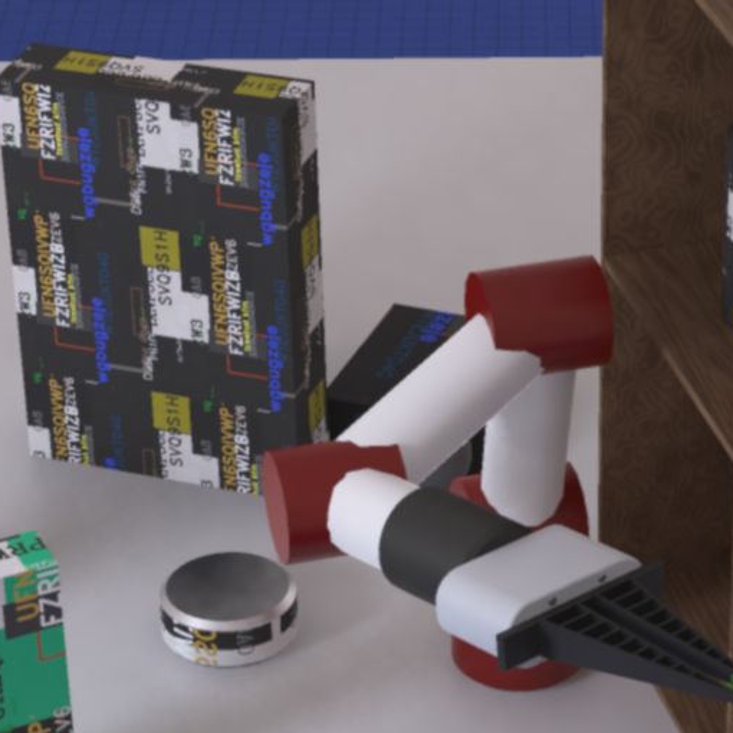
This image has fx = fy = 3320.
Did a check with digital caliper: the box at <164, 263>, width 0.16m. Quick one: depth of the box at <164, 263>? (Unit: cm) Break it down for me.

Real span = 16.0 cm (as stated)
Endpoints: (14, 274), (321, 262)
Apparent span = sqrt((321 - 14)**2 + (274 - 262)**2) = 307 px
Distance = focal length * real span / apparent span = 3320 * 16.0 / 307 = 173.0 cm
